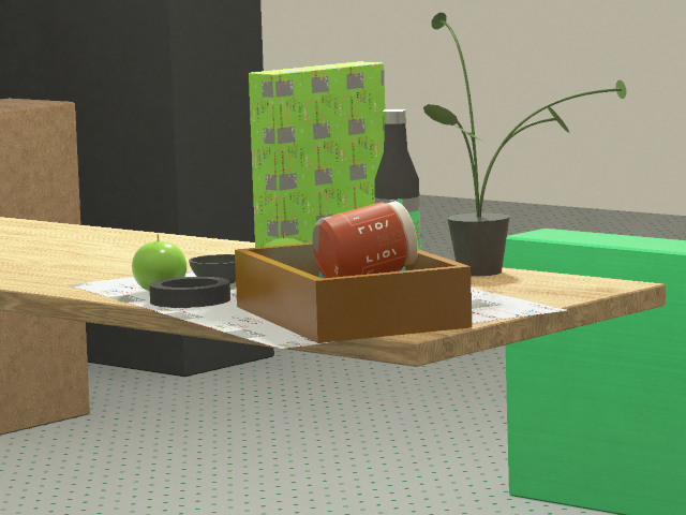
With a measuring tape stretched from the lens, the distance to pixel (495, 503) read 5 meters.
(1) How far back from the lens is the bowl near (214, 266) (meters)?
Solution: 3.68
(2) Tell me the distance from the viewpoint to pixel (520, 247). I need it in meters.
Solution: 4.96
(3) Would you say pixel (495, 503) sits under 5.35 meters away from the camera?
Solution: Yes.
